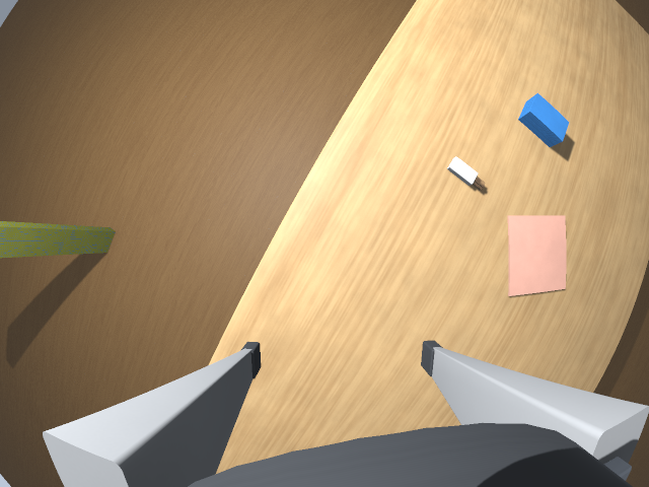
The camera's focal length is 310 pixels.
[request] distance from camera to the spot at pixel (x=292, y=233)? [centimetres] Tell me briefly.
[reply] The spot at pixel (x=292, y=233) sits about 36.8 cm away.
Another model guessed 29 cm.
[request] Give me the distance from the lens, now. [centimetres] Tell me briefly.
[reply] It's roughly 36.8 cm from the lens.
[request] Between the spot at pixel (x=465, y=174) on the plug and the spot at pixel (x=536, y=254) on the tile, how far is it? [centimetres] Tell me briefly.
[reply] I get 15.4 cm.
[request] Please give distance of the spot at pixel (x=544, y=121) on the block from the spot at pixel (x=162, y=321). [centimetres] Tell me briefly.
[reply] 144.8 cm
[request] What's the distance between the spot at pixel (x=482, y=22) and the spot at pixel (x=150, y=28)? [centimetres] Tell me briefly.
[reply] The distance is about 170.2 cm.
